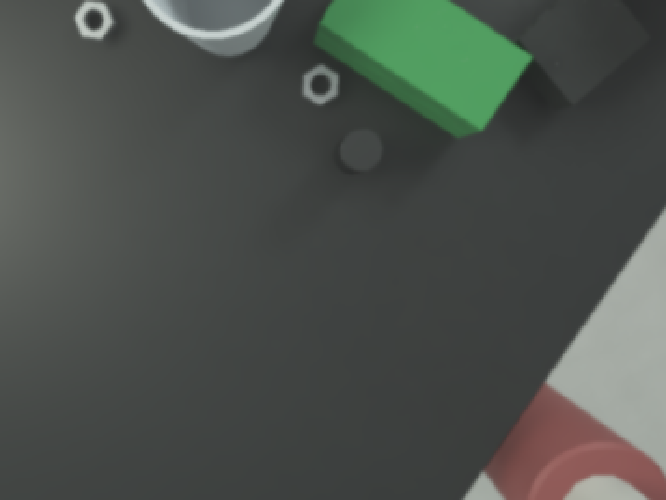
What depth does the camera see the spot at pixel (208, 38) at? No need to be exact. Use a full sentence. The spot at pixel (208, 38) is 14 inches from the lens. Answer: The range from the camera to the spot at pixel (208, 38) is 14 inches.
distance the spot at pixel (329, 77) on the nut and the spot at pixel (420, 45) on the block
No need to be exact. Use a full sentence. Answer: Taking depth into account, the spot at pixel (329, 77) on the nut and the spot at pixel (420, 45) on the block are 3 inches apart.
